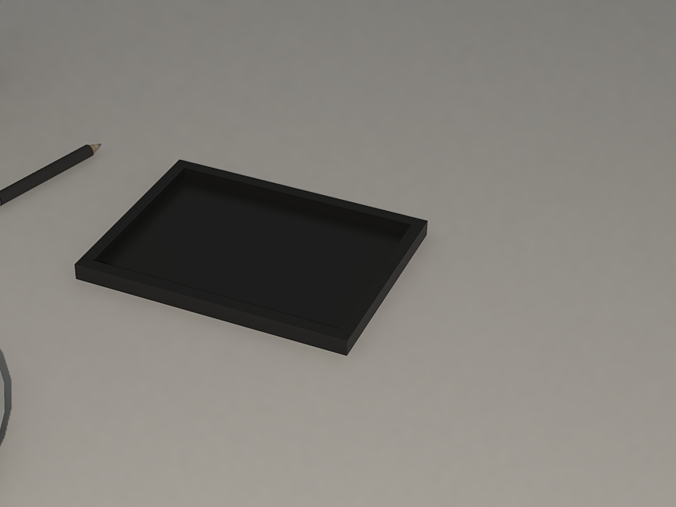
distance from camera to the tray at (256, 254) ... 813 millimetres
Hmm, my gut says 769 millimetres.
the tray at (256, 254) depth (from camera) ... 813 millimetres
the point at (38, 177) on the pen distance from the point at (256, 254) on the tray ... 157 millimetres
